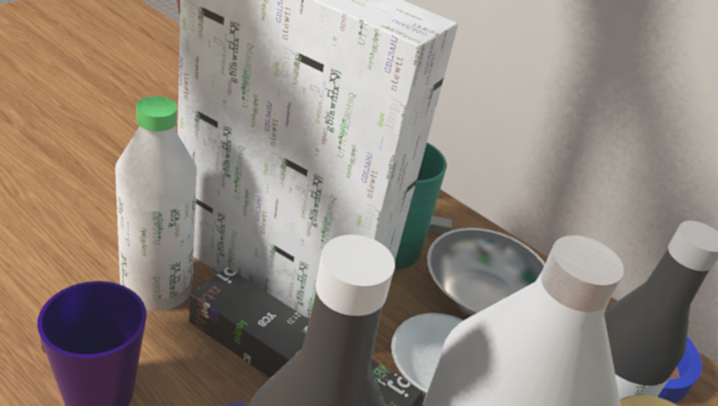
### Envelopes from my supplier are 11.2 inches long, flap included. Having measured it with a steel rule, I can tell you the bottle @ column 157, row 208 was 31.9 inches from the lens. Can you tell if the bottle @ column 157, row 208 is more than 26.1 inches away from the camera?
yes

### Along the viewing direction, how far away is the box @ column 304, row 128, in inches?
30.5

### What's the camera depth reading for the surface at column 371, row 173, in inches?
29.6

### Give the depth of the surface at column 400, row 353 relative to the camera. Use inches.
35.5

